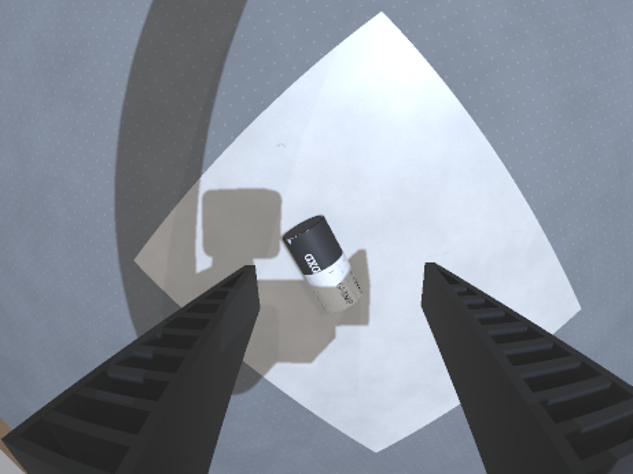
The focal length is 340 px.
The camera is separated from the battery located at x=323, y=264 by 0.176 meters.
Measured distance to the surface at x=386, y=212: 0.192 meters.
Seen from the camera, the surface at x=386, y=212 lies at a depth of 0.192 meters.
